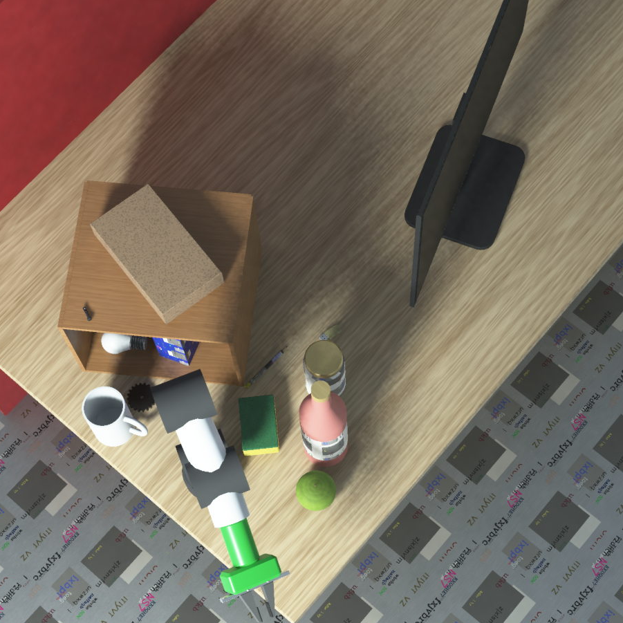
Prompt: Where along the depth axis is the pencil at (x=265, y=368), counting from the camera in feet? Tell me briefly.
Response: Roughly 8.2 feet.

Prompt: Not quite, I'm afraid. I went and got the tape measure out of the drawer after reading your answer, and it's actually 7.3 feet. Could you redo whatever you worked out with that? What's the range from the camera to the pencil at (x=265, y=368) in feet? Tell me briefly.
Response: The depth is 7.3 feet.

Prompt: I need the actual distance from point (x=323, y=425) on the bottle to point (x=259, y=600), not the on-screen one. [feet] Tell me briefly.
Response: 2.8 feet

